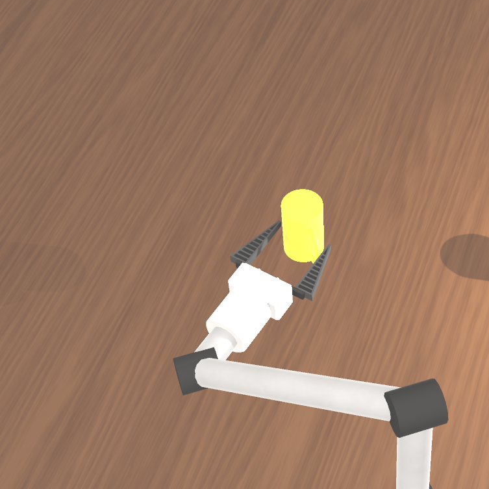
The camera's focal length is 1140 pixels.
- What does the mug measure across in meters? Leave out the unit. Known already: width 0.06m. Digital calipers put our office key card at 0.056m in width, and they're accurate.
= 0.06
